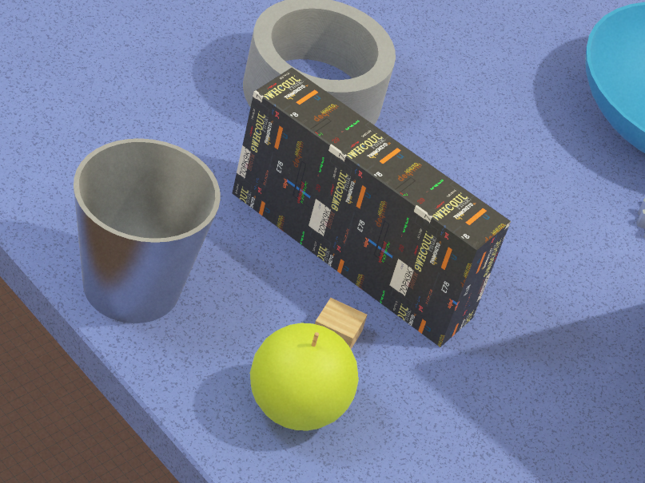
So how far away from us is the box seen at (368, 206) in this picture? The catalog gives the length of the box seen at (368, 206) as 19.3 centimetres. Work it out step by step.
Actual span ≈ 19.3 cm (given)
Endpoints: (247, 123), (483, 290)
Span in the image = √((483 - 247)² + (290 - 123)²) = 289 px
Focal length ≈ 1640 px
Distance = focal length · actual span / span in the image = 1640 · 19.3 / 289 = 109.5 cm
